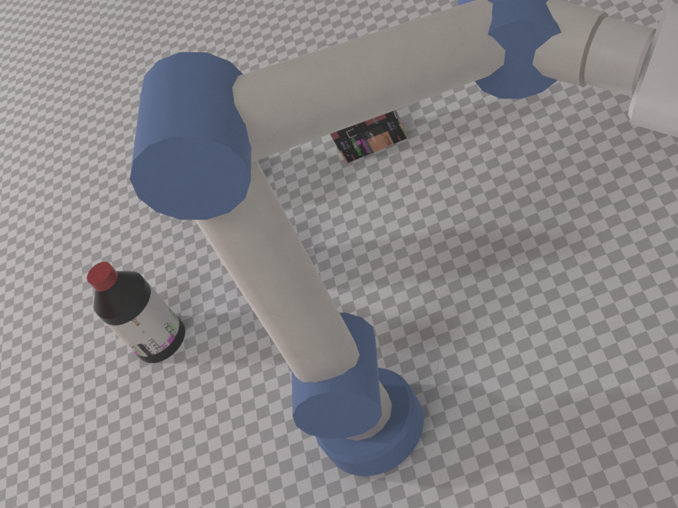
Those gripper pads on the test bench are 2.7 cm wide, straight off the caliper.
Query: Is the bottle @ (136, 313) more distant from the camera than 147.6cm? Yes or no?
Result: no
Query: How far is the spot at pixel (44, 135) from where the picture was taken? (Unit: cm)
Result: Along the camera's viewing axis, the spot at pixel (44, 135) is 153.6cm out.
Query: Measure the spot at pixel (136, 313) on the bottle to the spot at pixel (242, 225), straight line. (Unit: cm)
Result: Going straight from the spot at pixel (136, 313) on the bottle to the spot at pixel (242, 225) covers 41.4cm.
